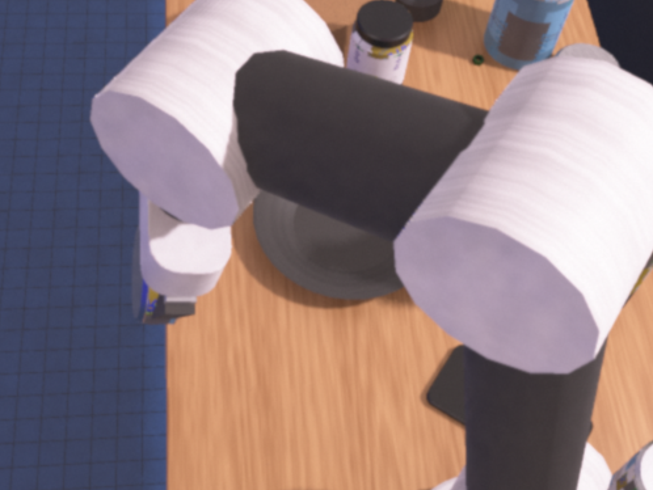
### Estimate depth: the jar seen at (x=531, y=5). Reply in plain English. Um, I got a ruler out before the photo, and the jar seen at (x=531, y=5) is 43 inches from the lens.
The stated value is 43 inches.

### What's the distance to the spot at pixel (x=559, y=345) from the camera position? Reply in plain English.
That's 17.1 inches.

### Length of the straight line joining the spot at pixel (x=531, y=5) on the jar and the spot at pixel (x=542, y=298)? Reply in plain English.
Straight line: 29.5 inches.

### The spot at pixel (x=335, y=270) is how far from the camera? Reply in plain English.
That's 40 inches.

